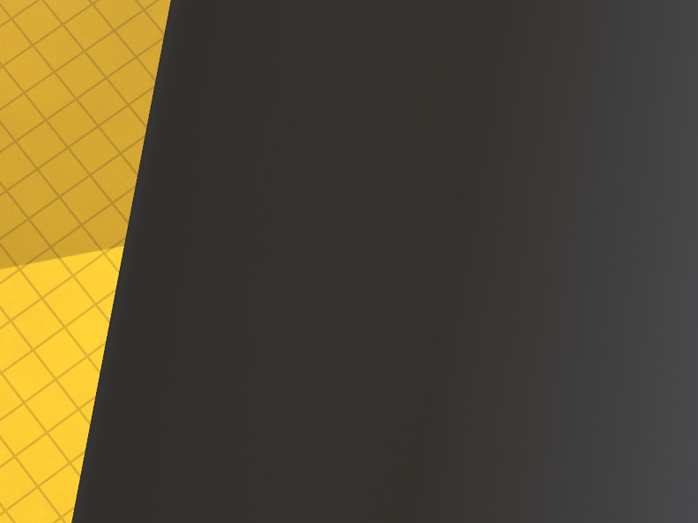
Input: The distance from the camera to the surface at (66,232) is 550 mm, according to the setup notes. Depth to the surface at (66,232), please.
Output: 550 mm.
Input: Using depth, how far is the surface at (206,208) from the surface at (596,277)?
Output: About 34 mm.
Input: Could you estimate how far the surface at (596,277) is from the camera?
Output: About 156 mm.
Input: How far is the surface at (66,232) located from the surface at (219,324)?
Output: About 392 mm.
